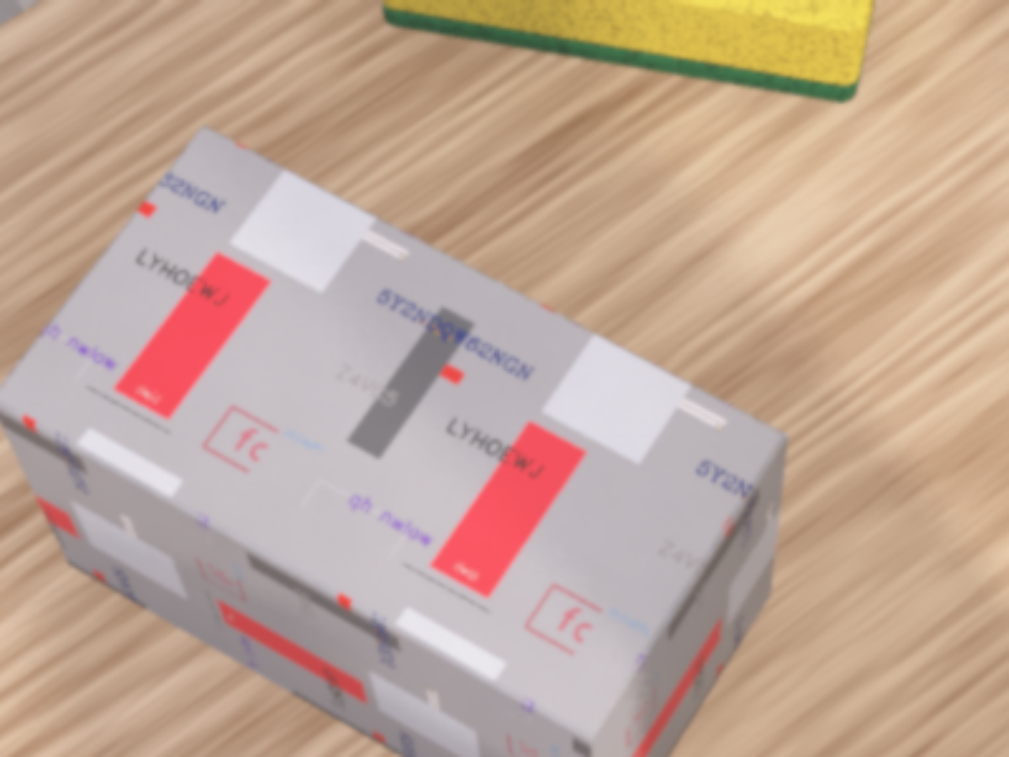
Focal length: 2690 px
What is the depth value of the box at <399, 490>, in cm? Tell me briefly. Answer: Roughly 46.6 cm from the viewpoint.
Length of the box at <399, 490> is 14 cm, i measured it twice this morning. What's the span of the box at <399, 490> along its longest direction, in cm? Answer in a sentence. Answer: It's 14 cm long.
